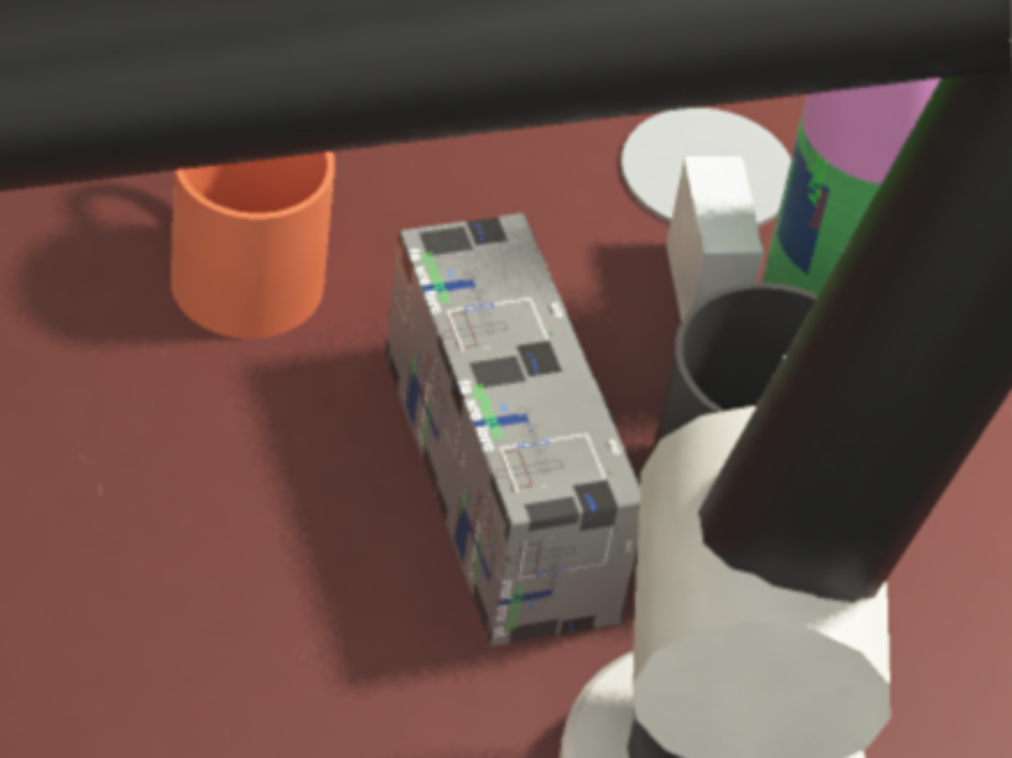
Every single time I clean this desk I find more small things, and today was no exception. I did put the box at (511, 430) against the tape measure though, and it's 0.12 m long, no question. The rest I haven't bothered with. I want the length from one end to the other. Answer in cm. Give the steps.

Actual span ≈ 12.0 cm (as stated)
No estimate is needed, so the answer is 12.0 cm.
